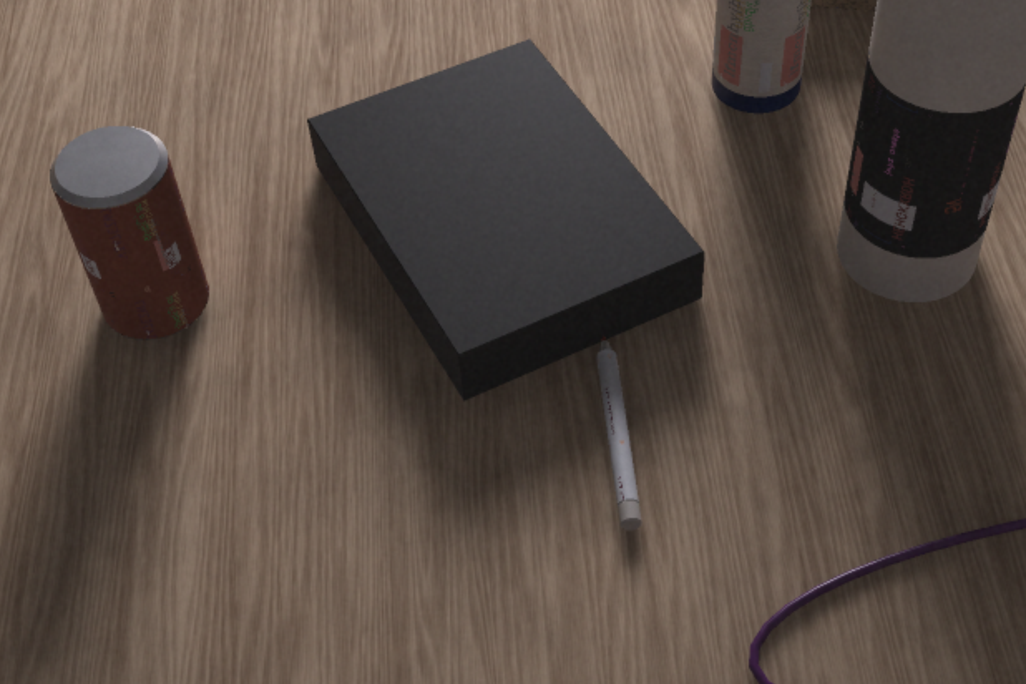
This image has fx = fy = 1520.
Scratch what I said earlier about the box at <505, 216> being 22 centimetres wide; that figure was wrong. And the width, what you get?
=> About 17 centimetres
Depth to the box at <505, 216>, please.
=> About 93.1 centimetres
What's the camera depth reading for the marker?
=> About 86.3 centimetres
